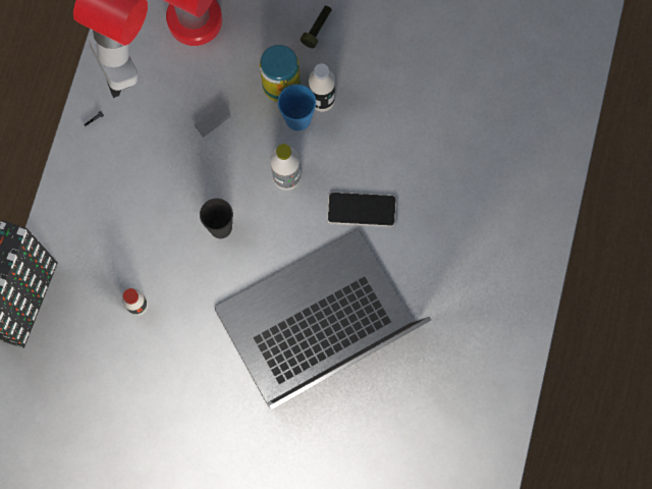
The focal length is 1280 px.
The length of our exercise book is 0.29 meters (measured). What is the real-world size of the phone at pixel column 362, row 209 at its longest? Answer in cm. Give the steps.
Distance ~ 268.2 cm
Opposite edges: (328, 207), (395, 211)
Size in the image = sqrt((395 - 328)**2 + (211 - 207)**2) = 67 px
Actual size = distance * size in the image / focal length = 268.2 * 67 / 1280 = 14.0 cm
